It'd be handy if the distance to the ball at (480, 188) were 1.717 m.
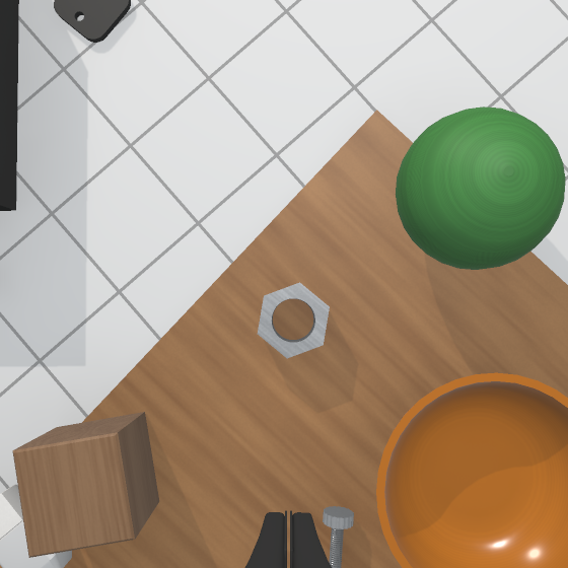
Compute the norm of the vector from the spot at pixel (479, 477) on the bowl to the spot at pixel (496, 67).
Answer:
Approx. 0.167 m.
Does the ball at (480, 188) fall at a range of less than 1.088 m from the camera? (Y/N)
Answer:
Y.
